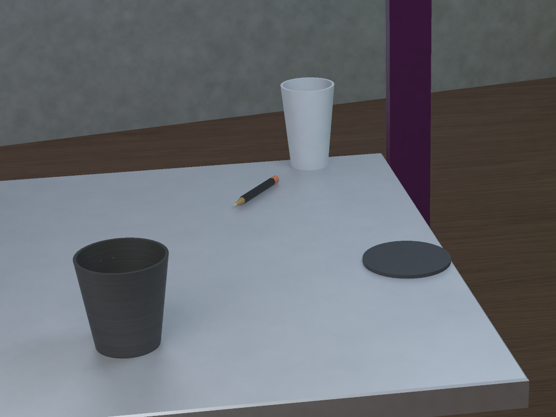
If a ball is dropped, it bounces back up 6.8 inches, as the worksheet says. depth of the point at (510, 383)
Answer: 44.4 inches.
